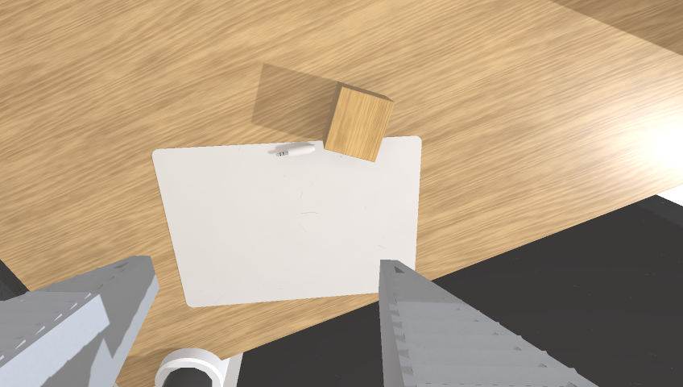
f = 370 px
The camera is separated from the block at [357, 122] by 35.4 cm.
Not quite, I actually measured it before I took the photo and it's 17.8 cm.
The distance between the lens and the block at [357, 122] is 17.8 cm.
